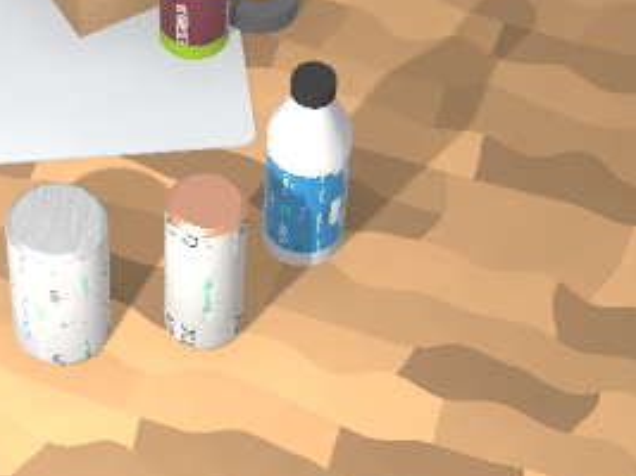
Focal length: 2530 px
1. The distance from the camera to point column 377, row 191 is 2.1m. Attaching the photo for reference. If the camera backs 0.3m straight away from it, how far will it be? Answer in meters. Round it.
Going by the figure you gave, it's 2.4m.
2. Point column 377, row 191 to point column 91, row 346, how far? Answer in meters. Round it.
It comes to 0.3m.
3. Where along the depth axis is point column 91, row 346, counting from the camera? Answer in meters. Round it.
2m from the camera.
